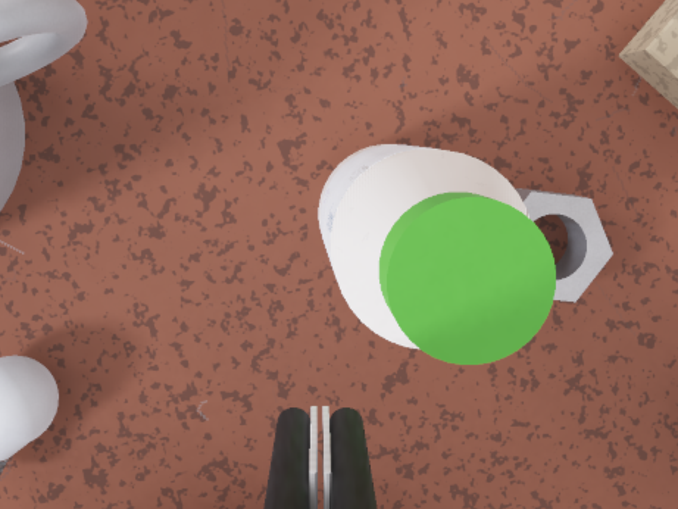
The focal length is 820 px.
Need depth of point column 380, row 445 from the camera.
276 millimetres

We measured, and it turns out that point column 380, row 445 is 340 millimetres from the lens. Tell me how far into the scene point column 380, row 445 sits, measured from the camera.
340 millimetres

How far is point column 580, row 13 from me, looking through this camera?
319 millimetres

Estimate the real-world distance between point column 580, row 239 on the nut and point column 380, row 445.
115 millimetres

